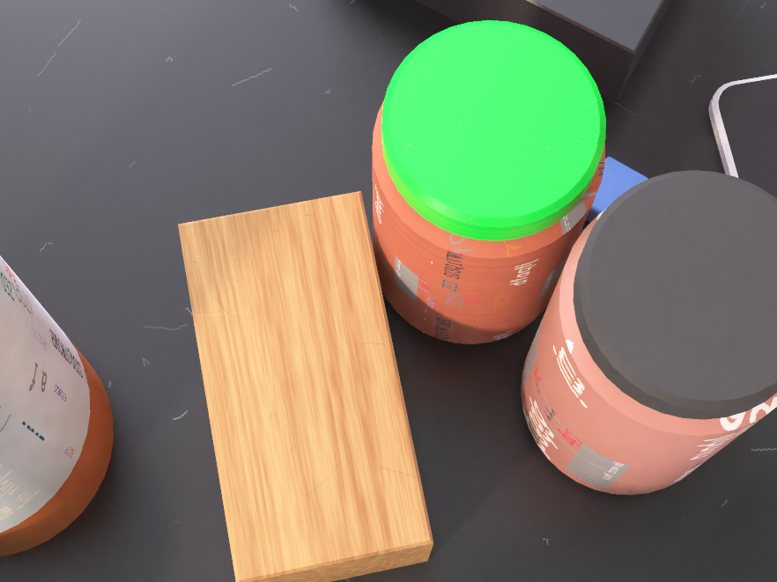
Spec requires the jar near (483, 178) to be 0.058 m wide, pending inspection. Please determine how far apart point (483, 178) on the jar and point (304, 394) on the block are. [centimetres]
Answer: 9.3
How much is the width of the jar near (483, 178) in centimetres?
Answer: 6.3
